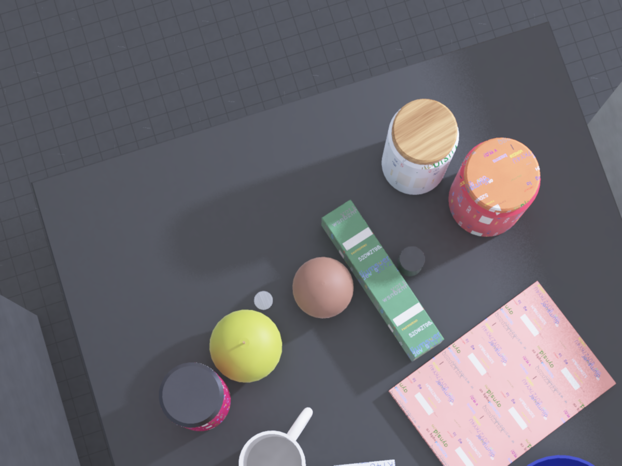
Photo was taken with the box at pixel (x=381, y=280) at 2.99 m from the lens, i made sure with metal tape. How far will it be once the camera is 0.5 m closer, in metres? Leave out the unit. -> 2.49
